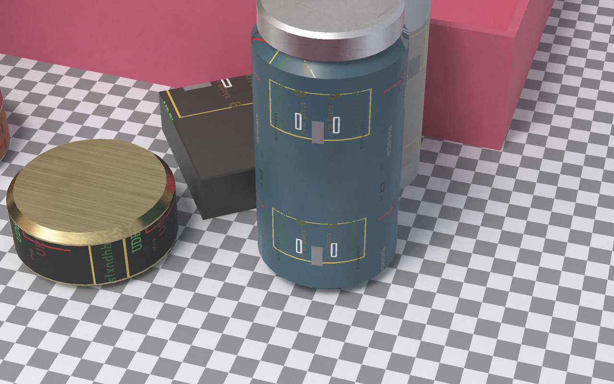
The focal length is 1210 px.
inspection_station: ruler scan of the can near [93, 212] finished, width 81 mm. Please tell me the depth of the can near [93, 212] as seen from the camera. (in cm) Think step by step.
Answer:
Real span ≈ 8.1 cm (as stated)
Edge pixels: (10, 225), (176, 199)
Span in pixels = √((176 − 10)² + (225 − 199)²) = 168 px
Depth = focal length × real span / span in pixels = 1210 × 8.1 / 168 = 58.3 cm
